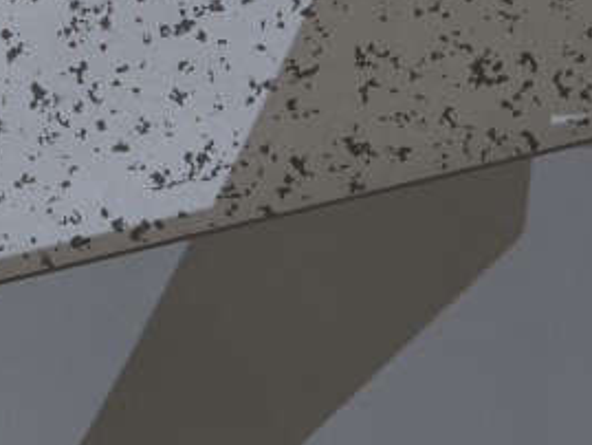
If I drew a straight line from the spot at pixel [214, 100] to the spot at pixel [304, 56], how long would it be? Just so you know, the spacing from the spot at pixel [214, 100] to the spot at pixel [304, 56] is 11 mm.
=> 11 mm
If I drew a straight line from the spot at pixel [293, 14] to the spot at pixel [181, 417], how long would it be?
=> 48 mm
